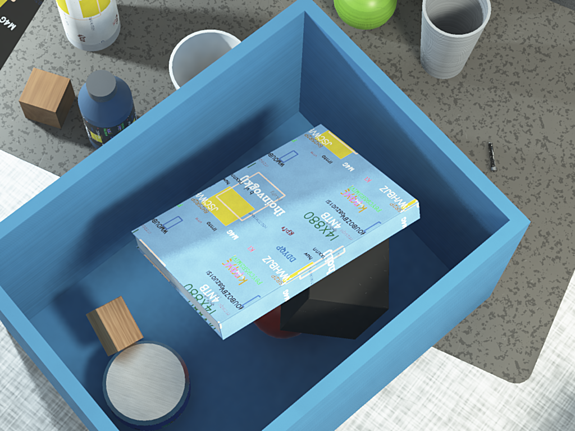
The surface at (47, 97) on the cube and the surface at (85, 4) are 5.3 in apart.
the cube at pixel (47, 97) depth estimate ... 66.6 in.
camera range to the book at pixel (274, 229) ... 55.9 in.
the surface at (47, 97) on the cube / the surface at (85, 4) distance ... 5.3 in.
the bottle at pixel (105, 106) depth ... 63.6 in.
